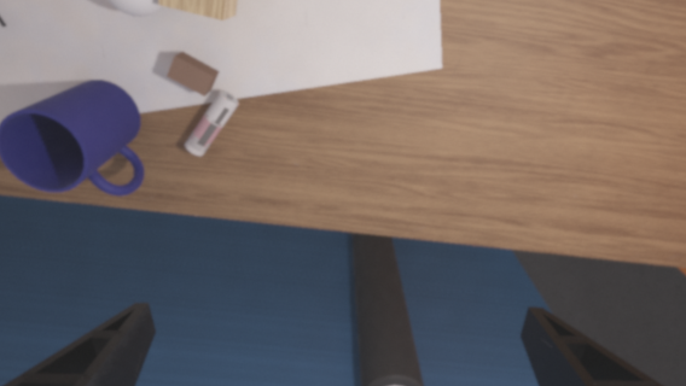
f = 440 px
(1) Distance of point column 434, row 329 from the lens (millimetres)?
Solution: Depth: 779 millimeters.
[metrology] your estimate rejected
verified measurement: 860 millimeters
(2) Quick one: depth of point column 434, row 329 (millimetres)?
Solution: 860 millimeters.
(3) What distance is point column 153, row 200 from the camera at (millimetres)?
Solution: 547 millimeters from the camera.
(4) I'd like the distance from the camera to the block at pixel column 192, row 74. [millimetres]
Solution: 452 millimeters from the camera.
